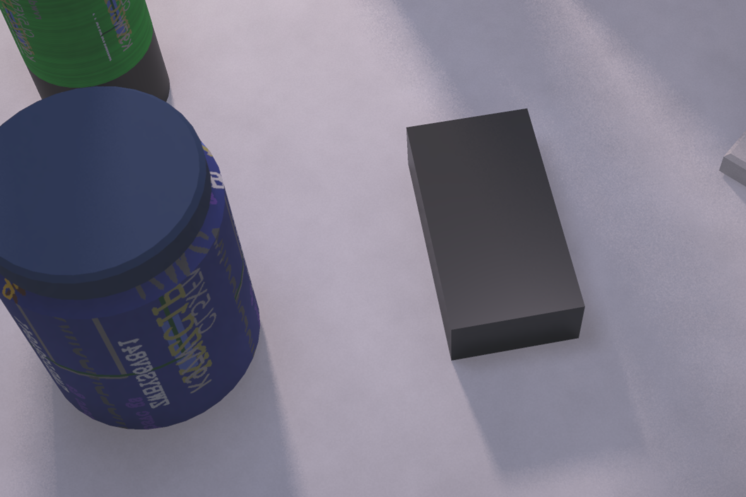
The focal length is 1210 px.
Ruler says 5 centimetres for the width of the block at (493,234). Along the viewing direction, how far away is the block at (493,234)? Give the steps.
True size: about 5.0 cm, as given
Endpoints: (426, 247), (558, 218)
Apparent size = sqrt((558 - 426)^2 + (247 - 218)^2) = 135 px
Distance = focal length * true size / apparent size = 1210 * 5.0 / 135 = 44.8 cm
